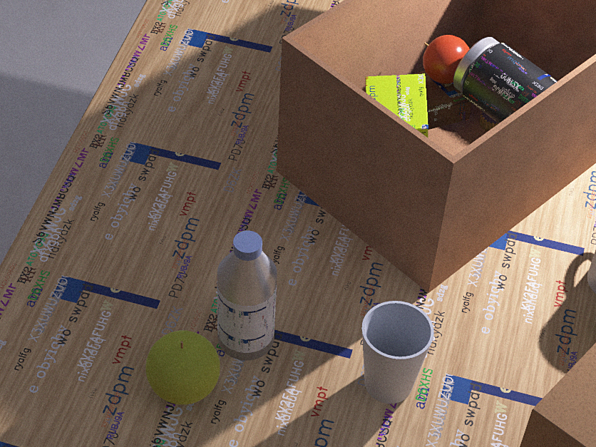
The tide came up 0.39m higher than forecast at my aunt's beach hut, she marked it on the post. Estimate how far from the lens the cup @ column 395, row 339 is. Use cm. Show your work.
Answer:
True size ≈ 6.7 cm
Opposite edges: (363, 352), (427, 352)
Apparent size = 427 - 363 = 64 px
Focal length ≈ 1310 px
Distance from the camera = focal length * true size / apparent size = 1310 * 6.7 / 64 = 137.1 cm
